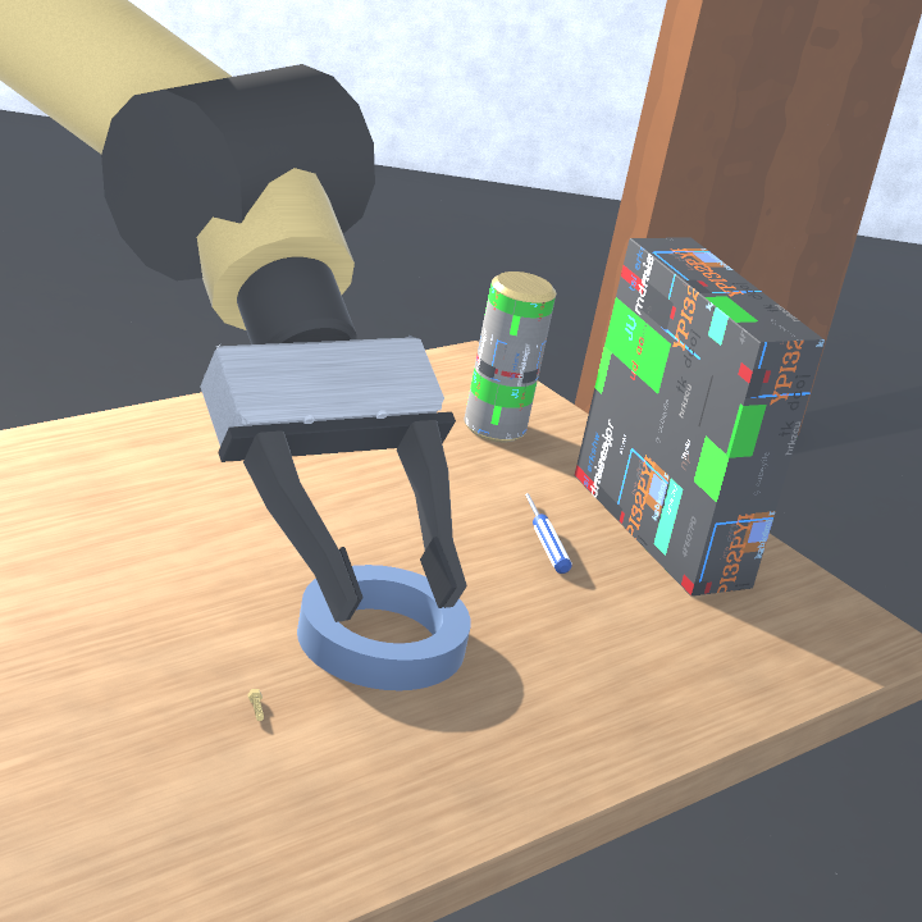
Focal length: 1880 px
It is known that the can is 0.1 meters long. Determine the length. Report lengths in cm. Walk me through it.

True size = 10.0 cm (your figure)
Answer: 10.0 cm
